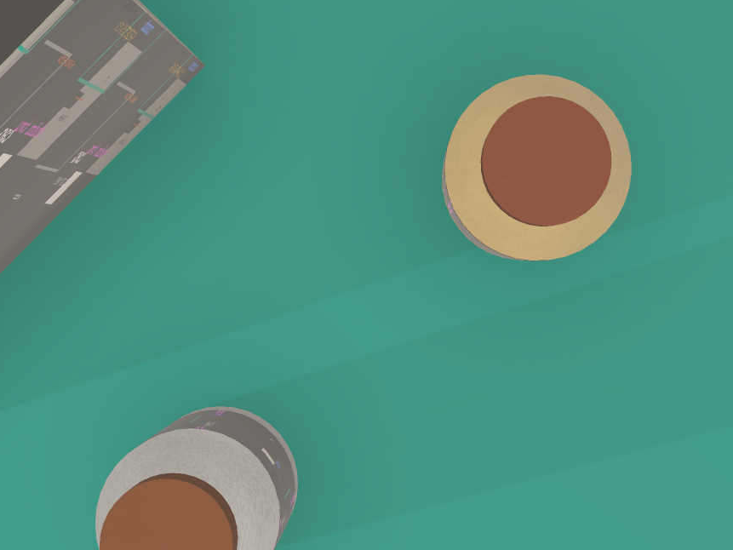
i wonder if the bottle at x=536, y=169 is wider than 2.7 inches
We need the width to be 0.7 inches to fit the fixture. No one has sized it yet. No
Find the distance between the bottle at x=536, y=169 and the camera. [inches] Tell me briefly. 19.4 inches or so.
